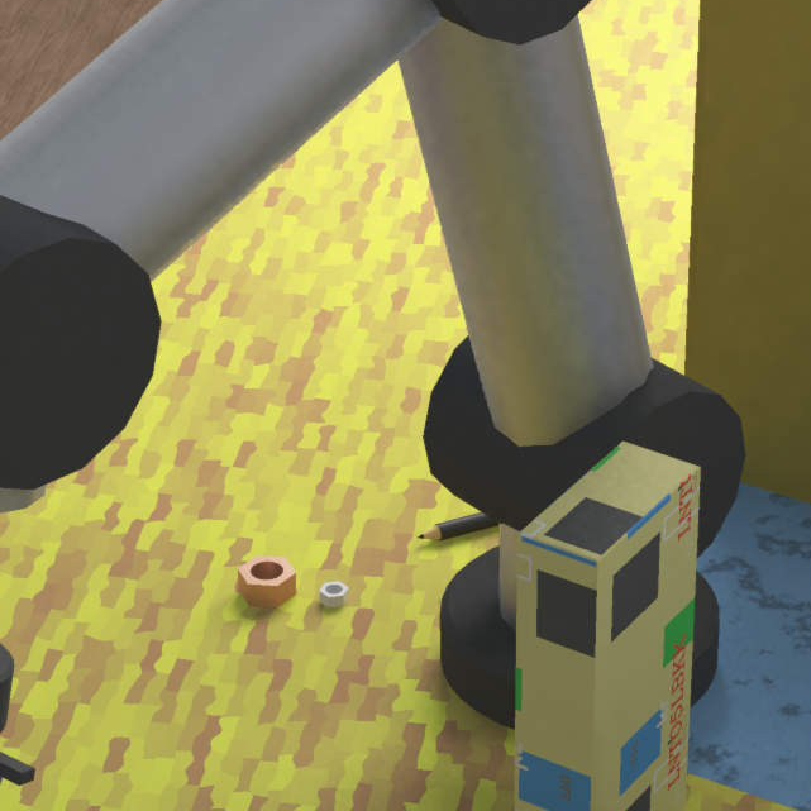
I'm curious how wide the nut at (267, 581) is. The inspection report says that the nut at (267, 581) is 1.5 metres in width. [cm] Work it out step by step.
1.5 metres can't be right, so I'll go by the picture.
Depth ≈ 169.4 cm
Endpoints: (238, 581), (295, 581)
Size in pixels = 295 − 238 = 57 px
Focal length ≈ 3370 px
Physical size = depth × size in pixels / focal length = 169.4 × 57 / 3370 = 2.9 cm
